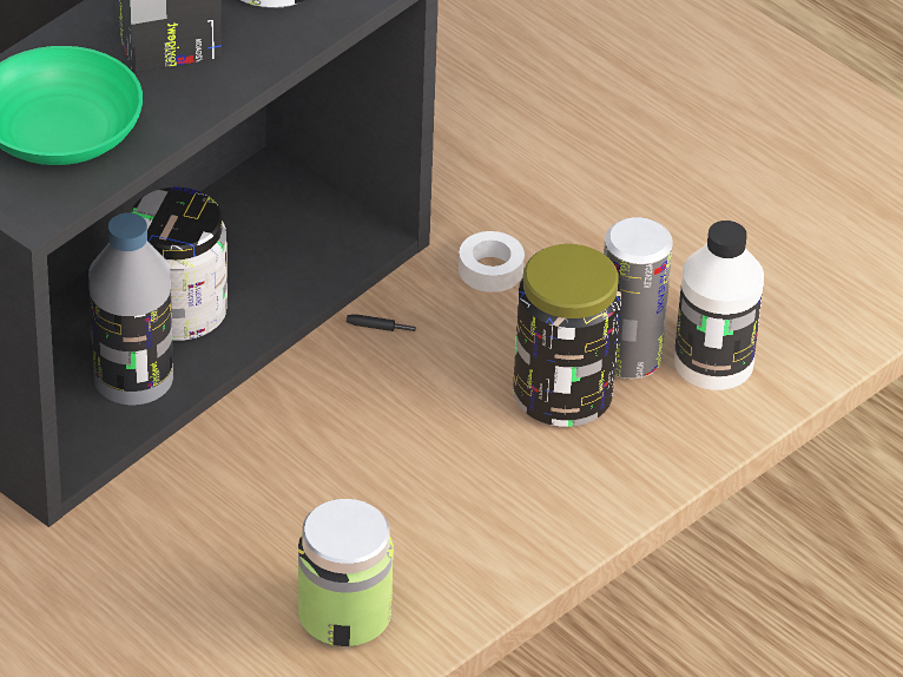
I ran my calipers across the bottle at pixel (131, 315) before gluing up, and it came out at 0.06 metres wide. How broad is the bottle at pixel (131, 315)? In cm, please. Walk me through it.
Real size = 6.0 cm (as stated)
So the width is 6.0 cm.
